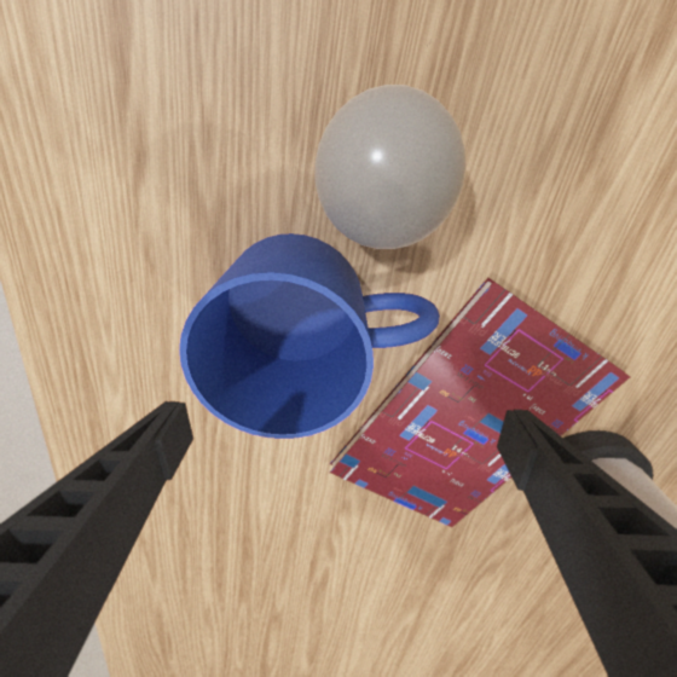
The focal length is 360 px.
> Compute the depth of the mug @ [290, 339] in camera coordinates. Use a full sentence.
Along the camera's viewing axis, the mug @ [290, 339] is 237mm out.
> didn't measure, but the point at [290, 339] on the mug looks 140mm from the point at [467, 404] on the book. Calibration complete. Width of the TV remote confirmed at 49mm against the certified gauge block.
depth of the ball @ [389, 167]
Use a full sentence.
Relative to the camera, the ball @ [389, 167] sits at a depth of 135mm.
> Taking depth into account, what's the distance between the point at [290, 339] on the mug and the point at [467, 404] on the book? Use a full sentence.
A string stretched from the point at [290, 339] on the mug to the point at [467, 404] on the book would measure 131mm.
